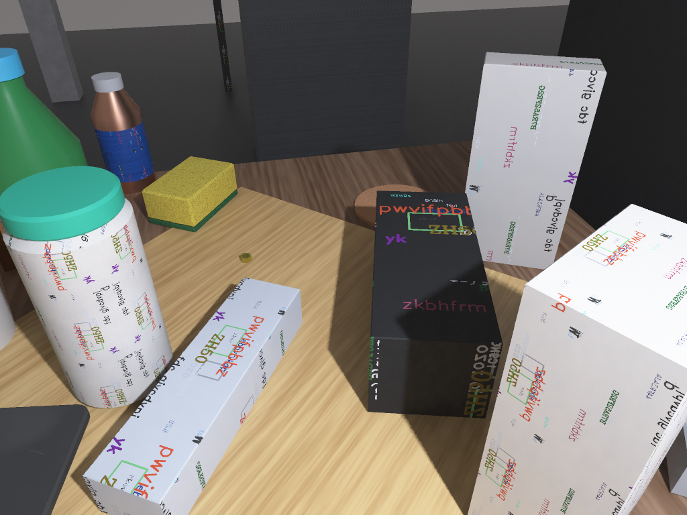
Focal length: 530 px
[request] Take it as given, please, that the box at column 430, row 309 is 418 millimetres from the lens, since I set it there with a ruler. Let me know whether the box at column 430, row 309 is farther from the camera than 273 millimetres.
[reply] yes
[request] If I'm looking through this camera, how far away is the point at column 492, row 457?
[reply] 318 millimetres
